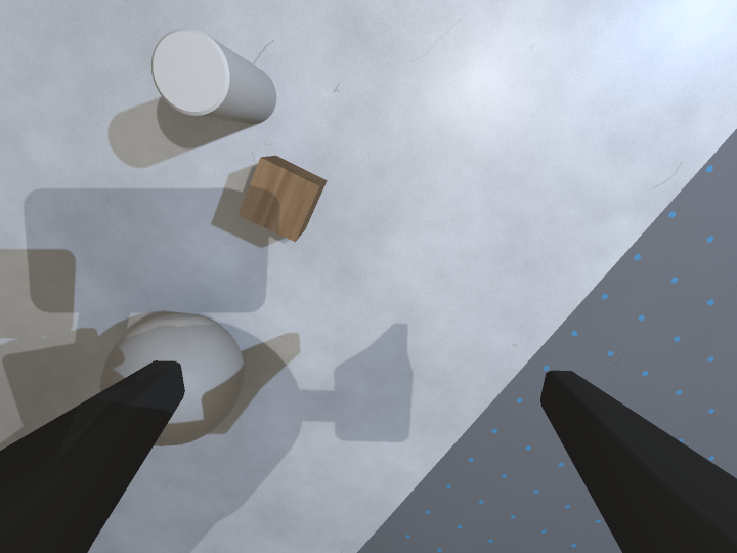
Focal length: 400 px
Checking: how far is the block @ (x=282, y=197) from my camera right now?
About 18 cm from the camera.
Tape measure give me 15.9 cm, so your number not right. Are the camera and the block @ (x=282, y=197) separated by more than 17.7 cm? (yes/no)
No
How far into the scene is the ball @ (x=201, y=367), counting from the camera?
16.2 cm.
